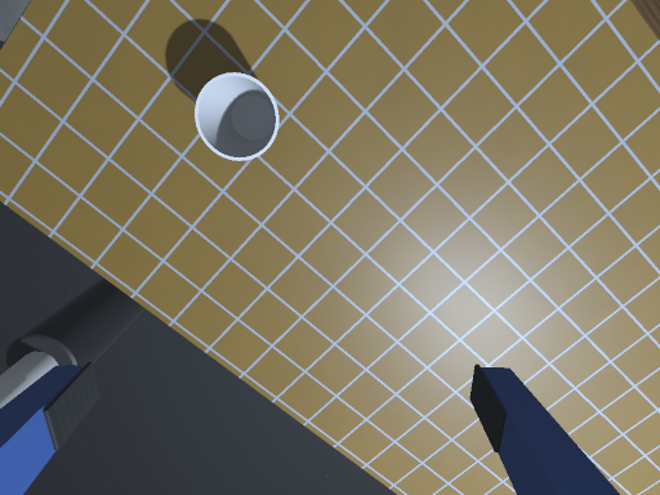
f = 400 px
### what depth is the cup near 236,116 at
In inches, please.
Roughly 16.8 inches from the viewpoint.

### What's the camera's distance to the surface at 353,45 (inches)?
Maybe 16.2 inches.

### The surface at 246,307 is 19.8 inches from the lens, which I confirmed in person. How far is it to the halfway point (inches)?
It works out to 9.9 inches.

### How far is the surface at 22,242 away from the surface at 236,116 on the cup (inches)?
47.6 inches

